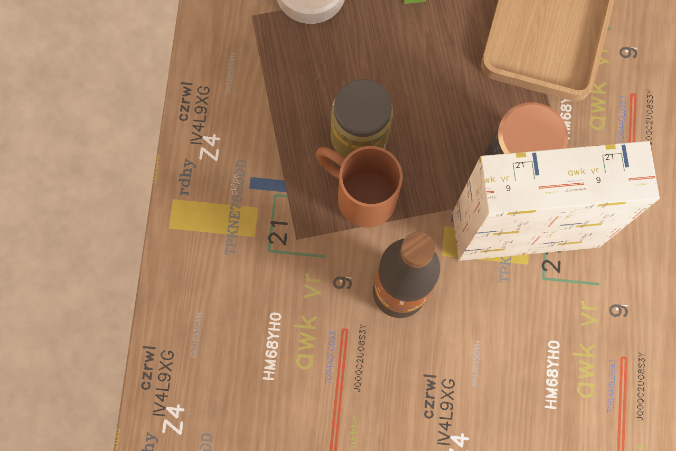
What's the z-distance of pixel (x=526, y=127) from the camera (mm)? 1104 mm
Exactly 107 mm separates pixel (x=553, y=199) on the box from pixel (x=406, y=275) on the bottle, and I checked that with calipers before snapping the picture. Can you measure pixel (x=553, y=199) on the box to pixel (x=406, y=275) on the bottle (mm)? 107 mm
